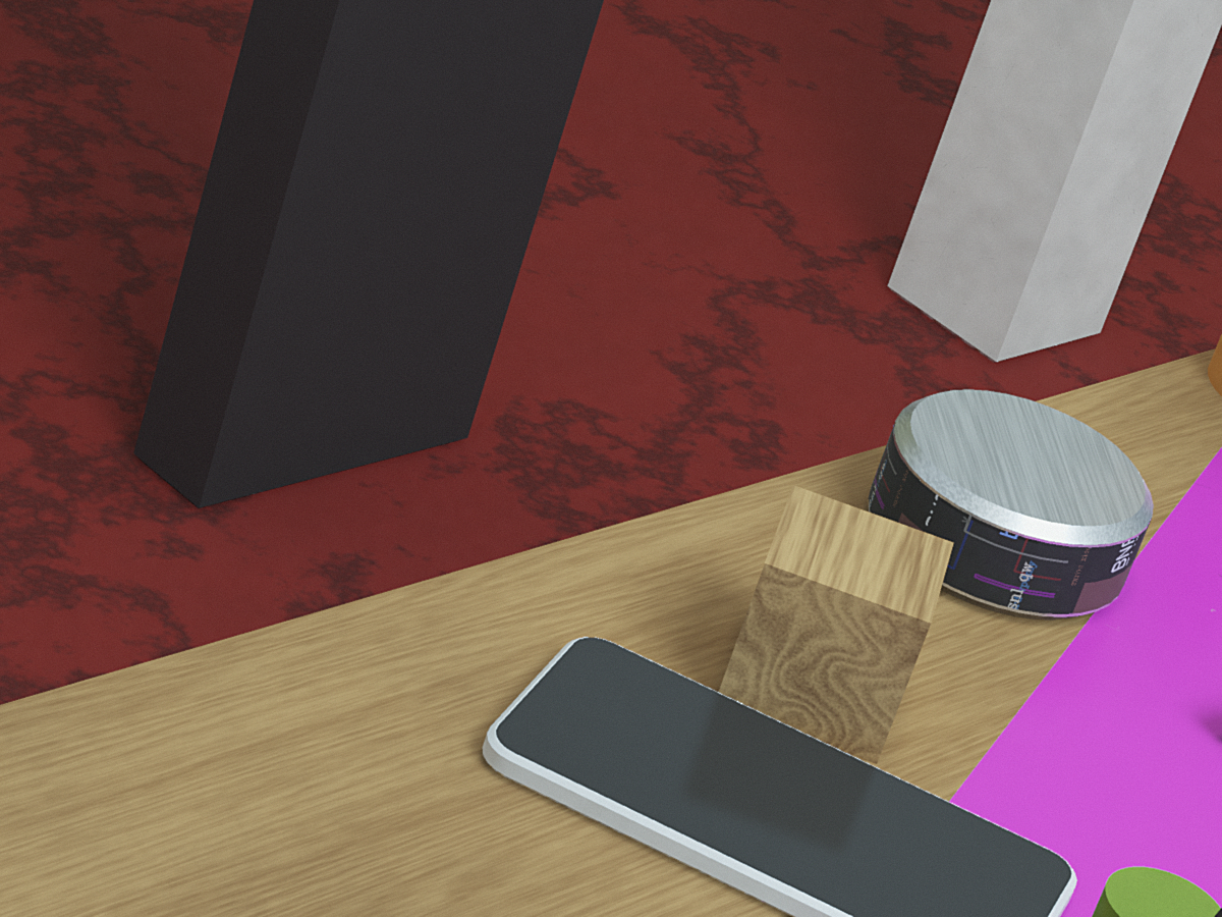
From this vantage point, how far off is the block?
114.5cm
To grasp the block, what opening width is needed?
4.9cm
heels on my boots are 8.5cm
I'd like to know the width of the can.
8.4cm
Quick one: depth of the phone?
111.5cm
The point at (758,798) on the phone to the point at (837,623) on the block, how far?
6cm
